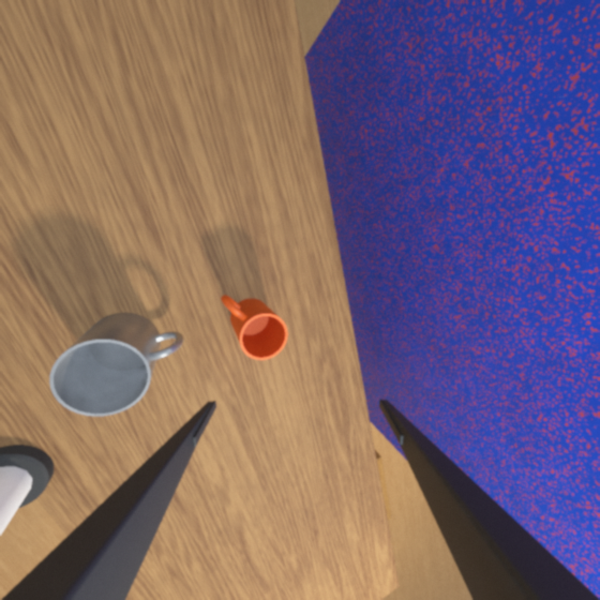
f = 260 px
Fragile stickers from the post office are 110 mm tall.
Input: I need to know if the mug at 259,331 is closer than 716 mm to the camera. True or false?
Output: true
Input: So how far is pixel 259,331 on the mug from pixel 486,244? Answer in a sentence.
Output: It comes to 496 mm.
